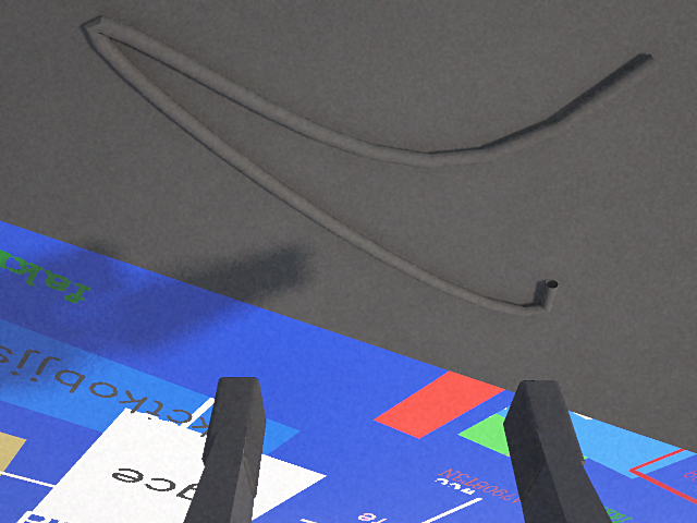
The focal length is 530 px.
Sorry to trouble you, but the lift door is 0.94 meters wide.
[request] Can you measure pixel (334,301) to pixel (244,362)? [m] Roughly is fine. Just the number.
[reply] 0.06
